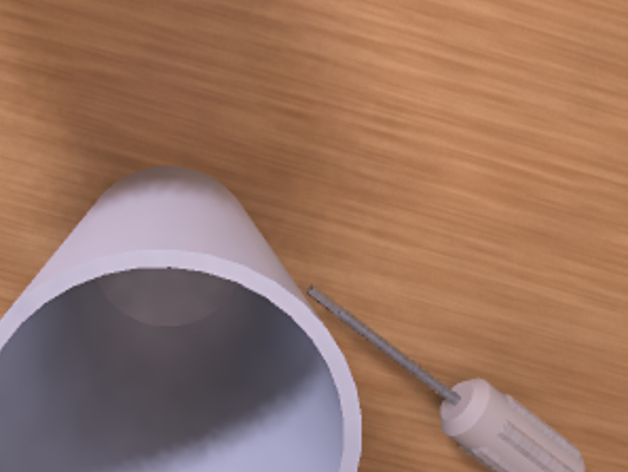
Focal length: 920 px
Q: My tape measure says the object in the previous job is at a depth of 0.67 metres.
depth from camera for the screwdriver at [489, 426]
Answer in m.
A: around 0.256 metres
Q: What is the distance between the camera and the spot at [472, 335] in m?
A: around 0.269 metres
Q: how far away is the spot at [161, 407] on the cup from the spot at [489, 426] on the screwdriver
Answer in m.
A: around 0.091 metres
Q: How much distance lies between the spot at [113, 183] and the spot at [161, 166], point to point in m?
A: around 0.014 metres
